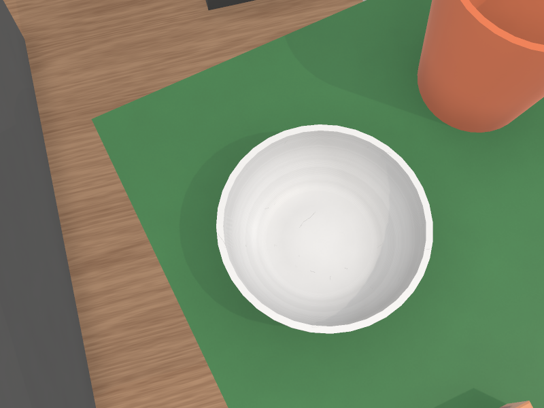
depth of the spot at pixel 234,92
375 millimeters
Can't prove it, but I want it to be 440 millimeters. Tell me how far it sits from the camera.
375 millimeters
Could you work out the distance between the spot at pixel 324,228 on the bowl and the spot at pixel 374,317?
57 millimeters
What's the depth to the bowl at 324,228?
350 millimeters
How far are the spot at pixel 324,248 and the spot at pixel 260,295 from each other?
42 millimeters
